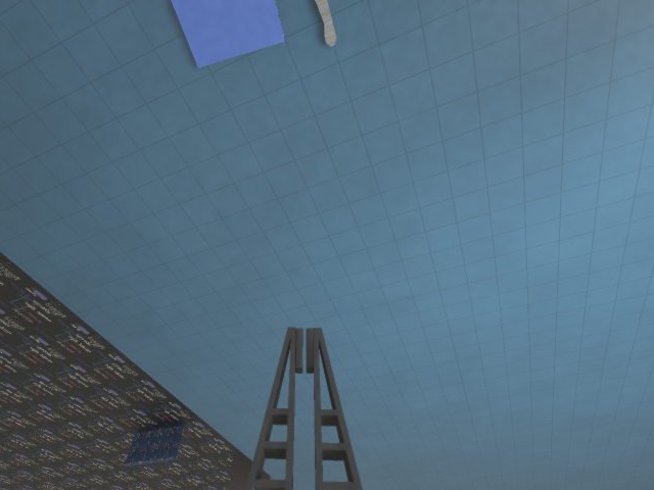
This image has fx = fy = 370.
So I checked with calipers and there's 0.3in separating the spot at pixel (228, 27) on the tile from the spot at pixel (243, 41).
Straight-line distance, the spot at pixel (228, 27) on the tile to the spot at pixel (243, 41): 0.3in.
